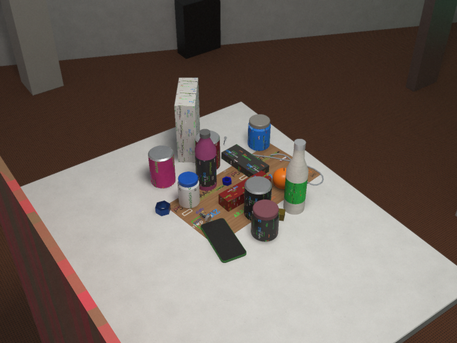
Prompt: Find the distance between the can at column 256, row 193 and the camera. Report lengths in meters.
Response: 1.55 metres.

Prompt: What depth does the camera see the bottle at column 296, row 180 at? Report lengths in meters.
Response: 1.56 metres.

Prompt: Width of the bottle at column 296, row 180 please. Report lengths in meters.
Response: 0.06 metres.

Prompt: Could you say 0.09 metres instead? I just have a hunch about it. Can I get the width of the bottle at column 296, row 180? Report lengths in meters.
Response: 0.06 metres.

